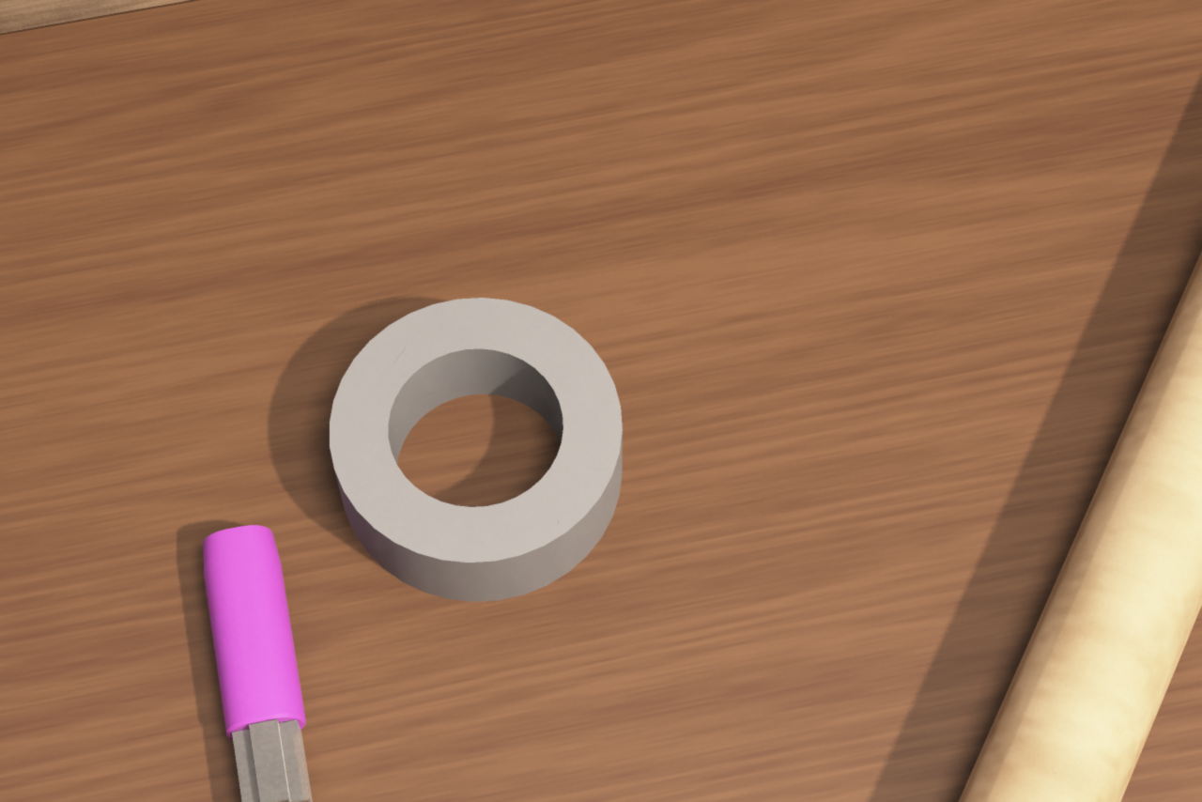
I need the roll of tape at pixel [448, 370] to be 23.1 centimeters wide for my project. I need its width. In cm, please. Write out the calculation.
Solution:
Distance ≈ 44.6 cm
Opposite edges: (331, 449), (622, 449)
Size in pixels = 622 − 331 = 291 px
Focal length ≈ 2450 px
True size = distance × size in pixels ÷ focal length = 44.6 × 291 ÷ 2450 = 5.3 cm
